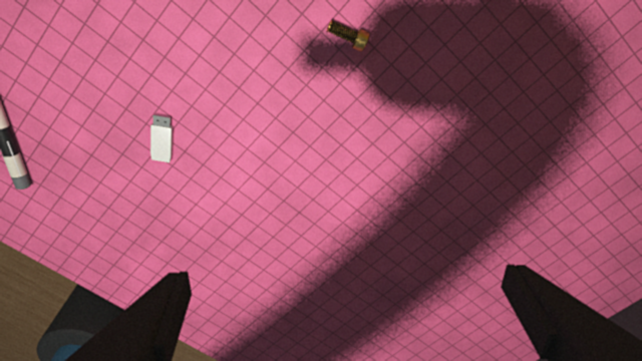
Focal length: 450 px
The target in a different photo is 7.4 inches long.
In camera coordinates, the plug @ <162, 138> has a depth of 15.2 inches.
